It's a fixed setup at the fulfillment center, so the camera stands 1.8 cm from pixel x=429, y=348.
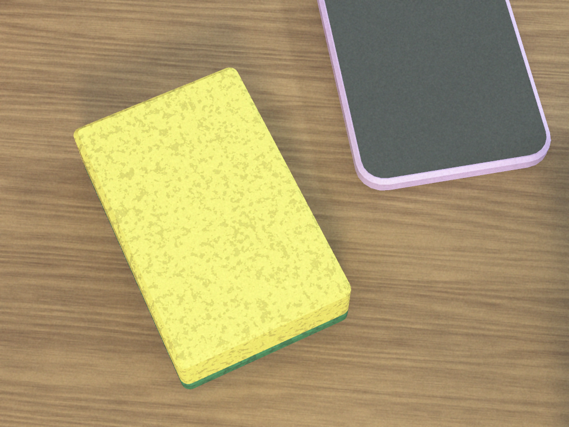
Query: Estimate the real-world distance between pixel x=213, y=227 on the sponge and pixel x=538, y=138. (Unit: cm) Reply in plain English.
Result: About 13.2 cm, straight-line.
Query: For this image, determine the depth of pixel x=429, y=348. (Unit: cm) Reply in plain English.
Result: That 1.8 cm doesn't fit this picture. I'd estimate 40.7 cm.
